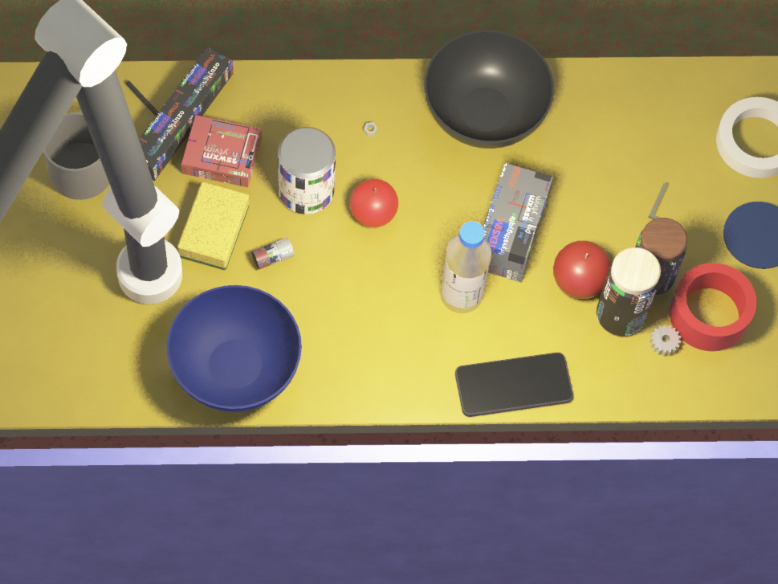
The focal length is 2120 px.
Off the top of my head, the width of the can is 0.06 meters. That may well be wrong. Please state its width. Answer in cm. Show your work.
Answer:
Distance ~ 270.4 cm
Endpoints: (278, 170), (334, 170)
Span in the image = 334 - 278 = 56 px
Physical span = distance * span in the image / focal length = 270.4 * 56 / 2120 = 7.1 cm
